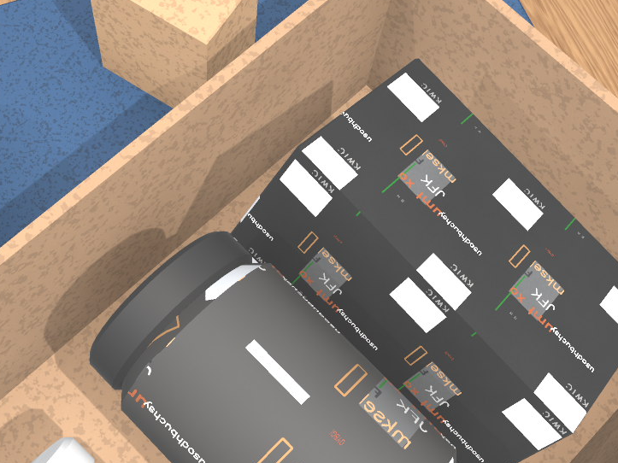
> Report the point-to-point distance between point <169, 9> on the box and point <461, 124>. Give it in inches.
5.4in.
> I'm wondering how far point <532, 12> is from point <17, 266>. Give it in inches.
50.9in.
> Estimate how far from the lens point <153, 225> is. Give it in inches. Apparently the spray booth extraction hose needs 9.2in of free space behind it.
16.7in.
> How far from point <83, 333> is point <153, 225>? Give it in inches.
2.6in.
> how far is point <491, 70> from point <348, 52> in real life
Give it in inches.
2.6in.
